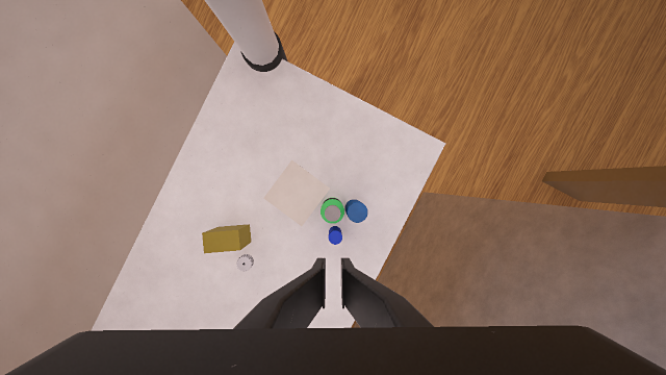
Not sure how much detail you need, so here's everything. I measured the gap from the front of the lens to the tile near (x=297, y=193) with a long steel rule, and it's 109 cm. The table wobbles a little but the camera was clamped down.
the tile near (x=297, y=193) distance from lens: 109 cm
